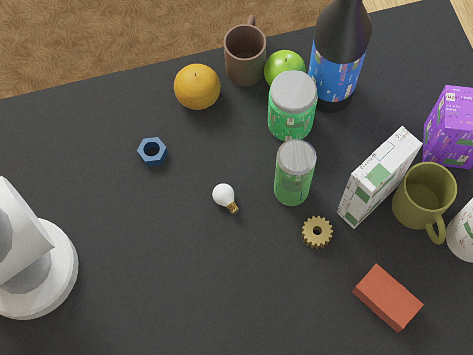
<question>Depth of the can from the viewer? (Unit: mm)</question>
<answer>858 millimetres</answer>
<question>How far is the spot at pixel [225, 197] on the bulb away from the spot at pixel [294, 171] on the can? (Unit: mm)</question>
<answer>142 millimetres</answer>
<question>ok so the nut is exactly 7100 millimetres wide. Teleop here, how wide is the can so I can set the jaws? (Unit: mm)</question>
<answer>50 millimetres</answer>
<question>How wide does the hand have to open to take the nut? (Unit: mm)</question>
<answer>About 40 millimetres, going by the photo. Is 7100 millimetres a typo?</answer>
